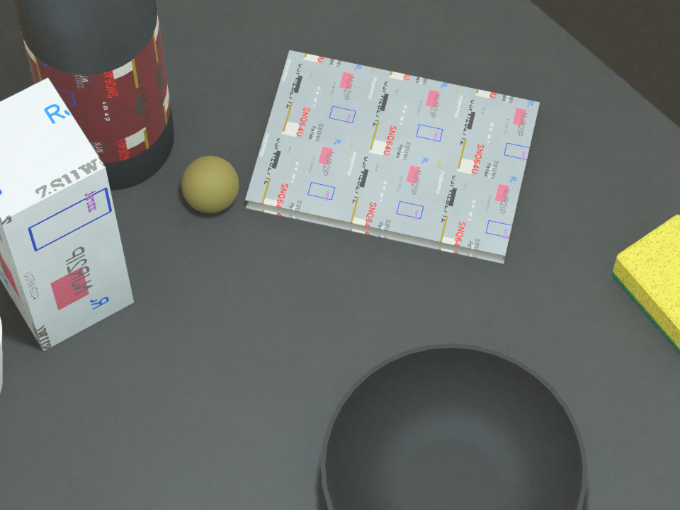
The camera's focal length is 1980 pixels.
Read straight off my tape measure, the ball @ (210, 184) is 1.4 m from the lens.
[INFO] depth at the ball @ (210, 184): 1.4 m
